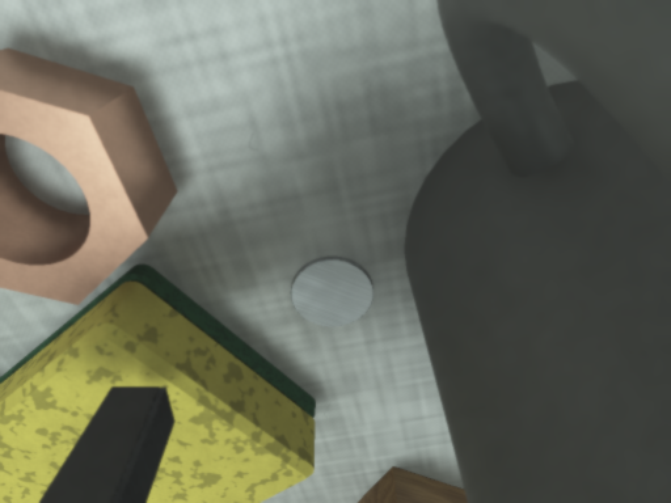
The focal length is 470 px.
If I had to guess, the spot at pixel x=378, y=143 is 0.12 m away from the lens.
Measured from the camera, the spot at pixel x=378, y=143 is 0.1 m away.
